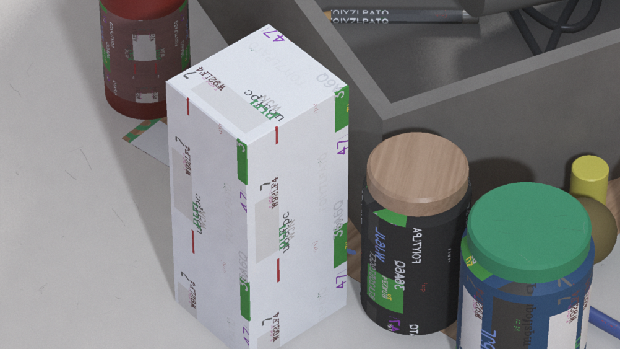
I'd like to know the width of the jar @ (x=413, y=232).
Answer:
0.06 metres
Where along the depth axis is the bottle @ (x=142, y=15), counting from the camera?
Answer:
1.87 metres
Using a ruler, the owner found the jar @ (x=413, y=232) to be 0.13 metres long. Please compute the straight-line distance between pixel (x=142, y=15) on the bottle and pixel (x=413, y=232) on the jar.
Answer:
0.27 metres
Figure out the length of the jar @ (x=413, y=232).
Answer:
0.13 metres
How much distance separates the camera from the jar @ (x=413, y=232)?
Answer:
1.78 metres
